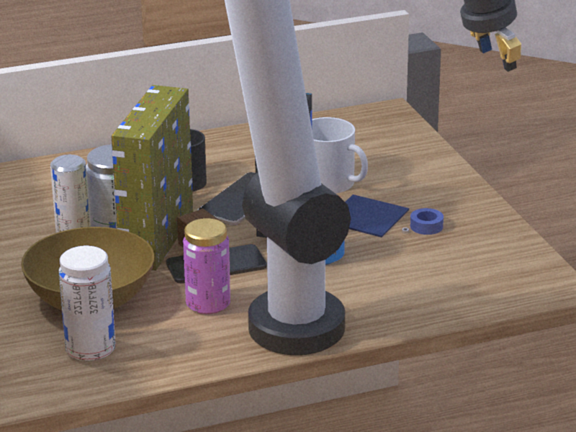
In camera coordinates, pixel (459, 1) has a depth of 4.82 m.
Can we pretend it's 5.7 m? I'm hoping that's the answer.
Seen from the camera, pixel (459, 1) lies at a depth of 4.82 m.
